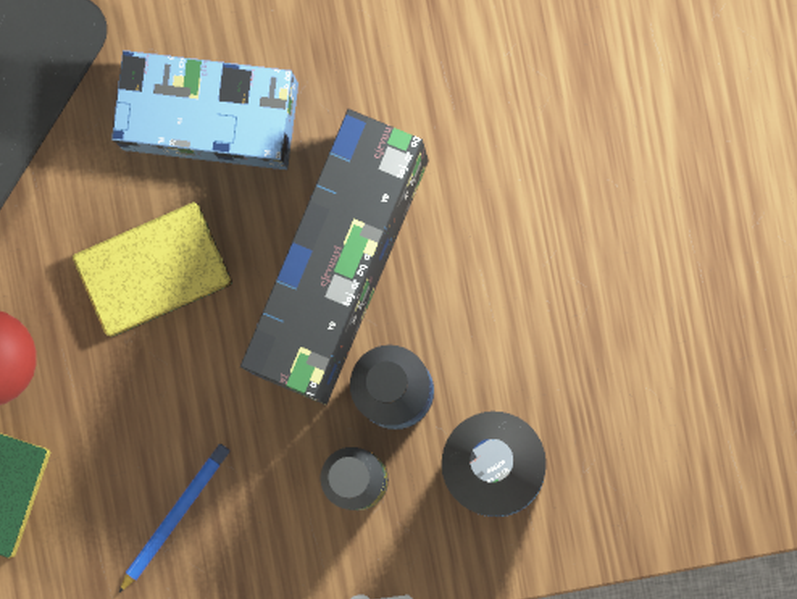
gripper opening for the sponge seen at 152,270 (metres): 0.07
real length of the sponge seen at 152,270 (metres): 0.11
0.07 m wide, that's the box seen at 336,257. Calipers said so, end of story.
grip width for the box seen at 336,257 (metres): 0.07
